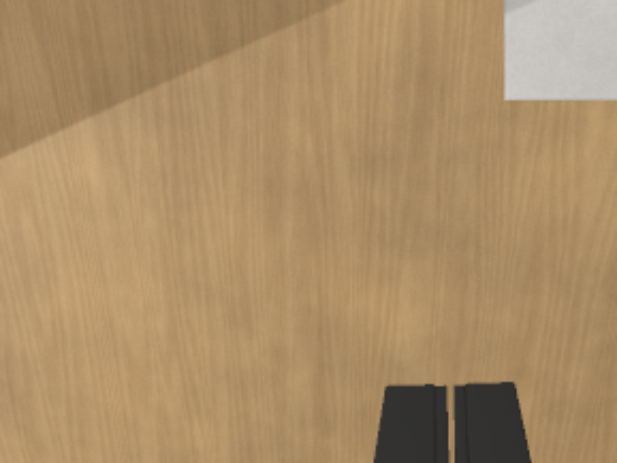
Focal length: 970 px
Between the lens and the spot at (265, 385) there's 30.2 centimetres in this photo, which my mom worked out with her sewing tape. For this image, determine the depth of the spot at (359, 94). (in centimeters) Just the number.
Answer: 24.3
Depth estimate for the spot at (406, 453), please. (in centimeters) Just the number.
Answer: 10.3
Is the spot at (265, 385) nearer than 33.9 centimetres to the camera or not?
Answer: yep
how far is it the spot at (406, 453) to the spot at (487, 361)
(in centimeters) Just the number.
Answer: 18.6
